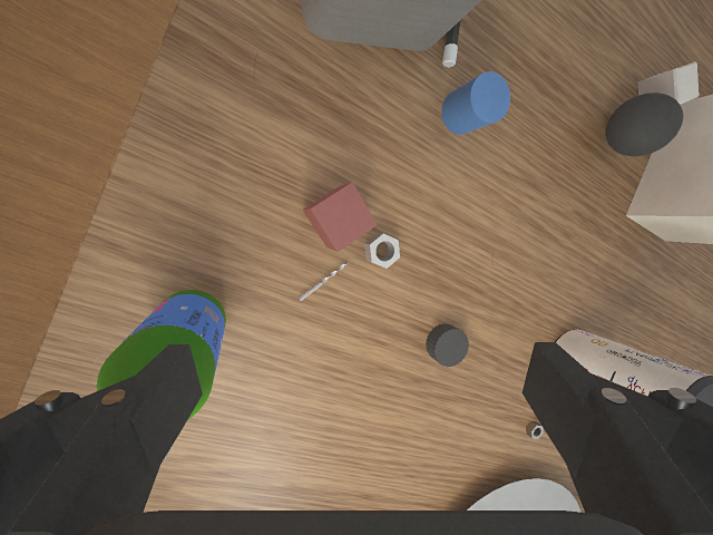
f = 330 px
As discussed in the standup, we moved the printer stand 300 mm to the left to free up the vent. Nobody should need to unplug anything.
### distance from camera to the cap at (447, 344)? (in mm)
302 mm

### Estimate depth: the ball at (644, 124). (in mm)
297 mm

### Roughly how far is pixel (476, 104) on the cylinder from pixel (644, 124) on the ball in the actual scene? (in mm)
178 mm

